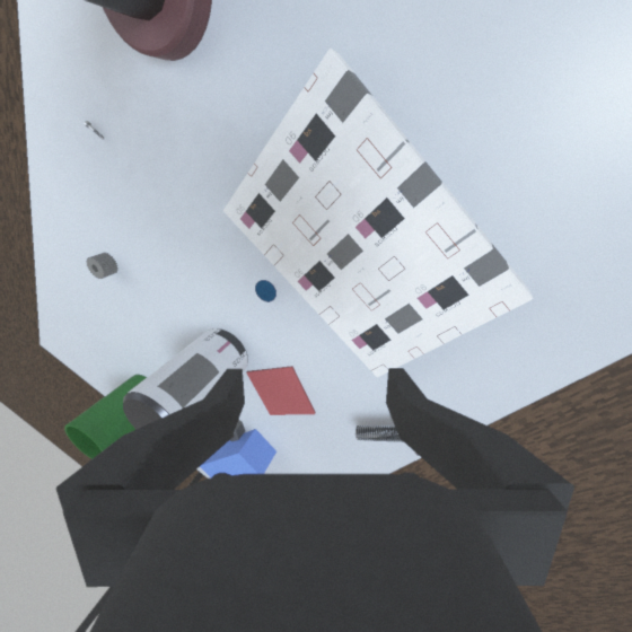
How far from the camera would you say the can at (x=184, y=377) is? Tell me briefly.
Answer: The camera is 29.9 cm from the can at (x=184, y=377).
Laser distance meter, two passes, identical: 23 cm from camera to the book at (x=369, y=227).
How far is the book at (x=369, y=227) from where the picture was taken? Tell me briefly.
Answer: It's 23 cm away.
